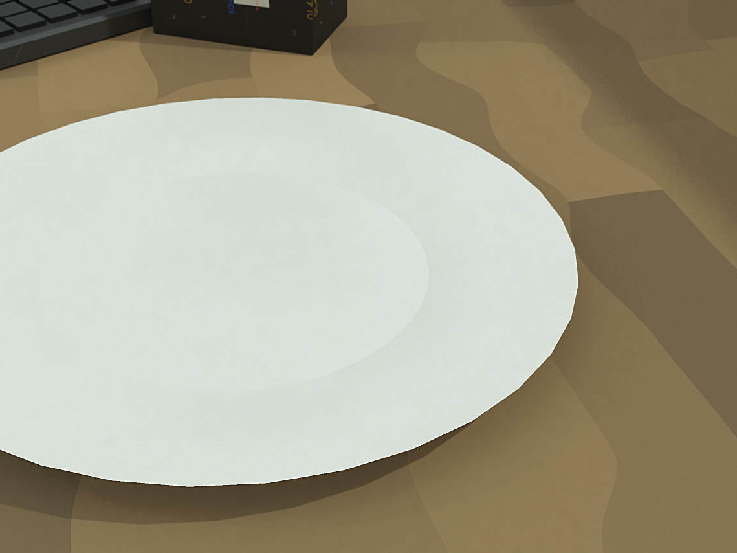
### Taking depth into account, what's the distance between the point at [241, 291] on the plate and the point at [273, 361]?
44 millimetres.

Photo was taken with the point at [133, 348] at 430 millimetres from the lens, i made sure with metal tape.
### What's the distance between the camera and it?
430 millimetres.

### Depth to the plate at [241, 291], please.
463 millimetres.

